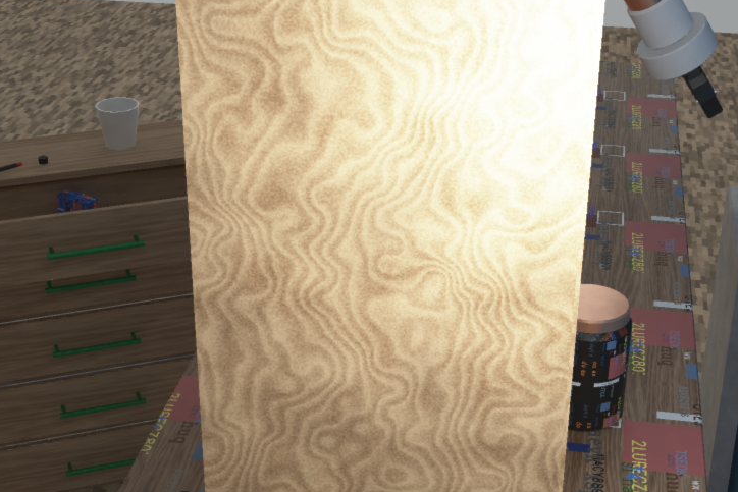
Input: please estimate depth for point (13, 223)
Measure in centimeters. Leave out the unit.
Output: 224.5
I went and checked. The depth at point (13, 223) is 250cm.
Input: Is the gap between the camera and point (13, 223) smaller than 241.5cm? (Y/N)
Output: N
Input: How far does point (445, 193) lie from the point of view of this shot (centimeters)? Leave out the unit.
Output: 94.7
